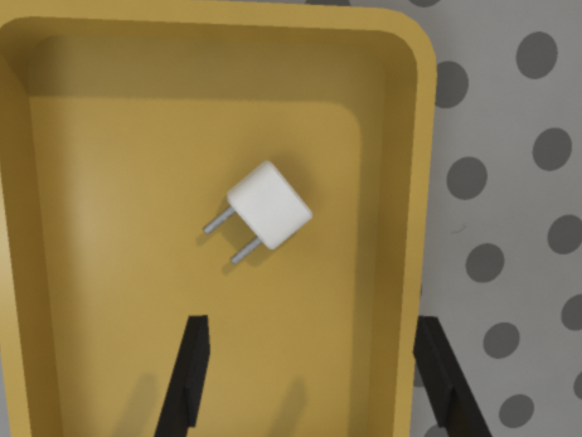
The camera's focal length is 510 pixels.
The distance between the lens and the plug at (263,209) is 22 centimeters.
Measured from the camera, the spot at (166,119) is 23 centimeters away.
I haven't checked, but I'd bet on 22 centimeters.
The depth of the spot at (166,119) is 23 centimeters.
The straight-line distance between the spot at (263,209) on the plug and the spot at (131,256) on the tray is 7 centimeters.
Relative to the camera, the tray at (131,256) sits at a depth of 24 centimeters.
